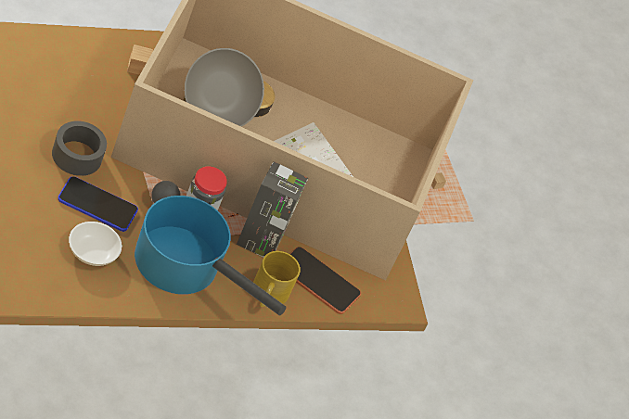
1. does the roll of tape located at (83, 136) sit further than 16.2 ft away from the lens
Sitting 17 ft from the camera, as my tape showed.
Yes.
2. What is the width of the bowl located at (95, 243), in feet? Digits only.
0.4
